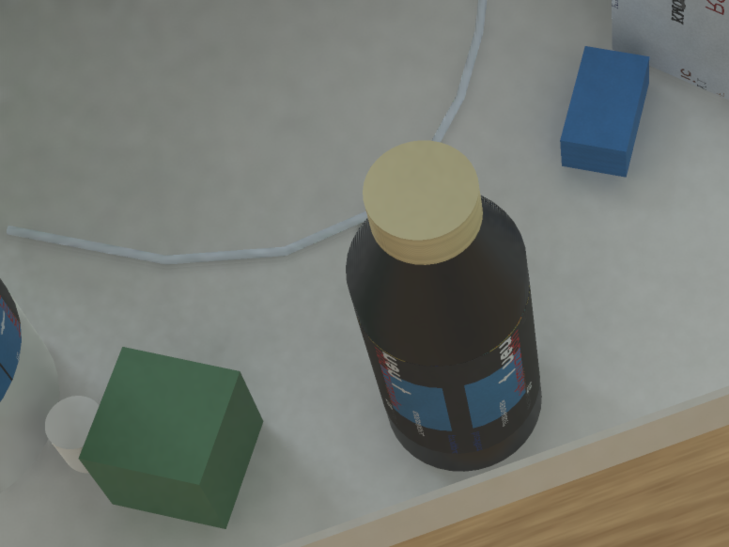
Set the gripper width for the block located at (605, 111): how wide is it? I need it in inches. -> ~1 inch
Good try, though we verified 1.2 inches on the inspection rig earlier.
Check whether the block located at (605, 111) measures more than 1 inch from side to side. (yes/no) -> Yes
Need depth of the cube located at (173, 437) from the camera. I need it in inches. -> ~25.3 inches
